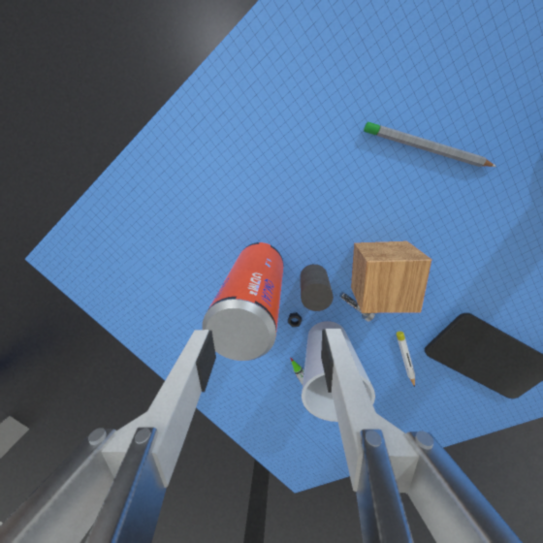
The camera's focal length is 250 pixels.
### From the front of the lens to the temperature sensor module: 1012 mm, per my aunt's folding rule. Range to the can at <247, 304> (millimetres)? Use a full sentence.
In camera coordinates, the can at <247, 304> has a depth of 166 mm.

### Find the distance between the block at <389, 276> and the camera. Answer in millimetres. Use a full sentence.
The camera is separated from the block at <389, 276> by 231 mm.

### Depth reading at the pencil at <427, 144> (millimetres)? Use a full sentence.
The pencil at <427, 144> has a depth from the camera of 227 mm.

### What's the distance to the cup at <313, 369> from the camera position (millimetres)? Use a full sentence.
The z-distance from the camera to the cup at <313, 369> is 249 mm.

